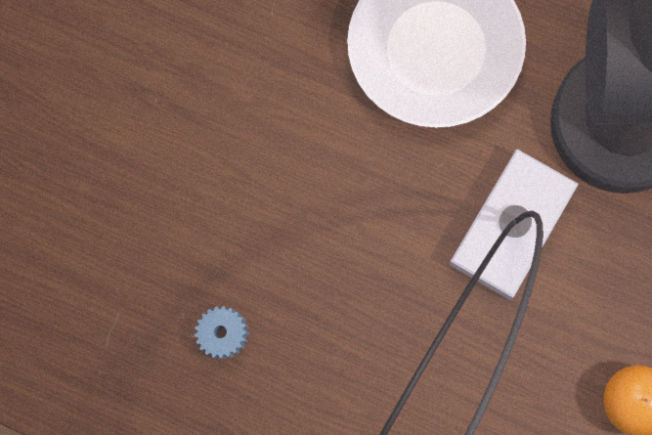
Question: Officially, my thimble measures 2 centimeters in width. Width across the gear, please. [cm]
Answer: roughly 4.6 centimeters

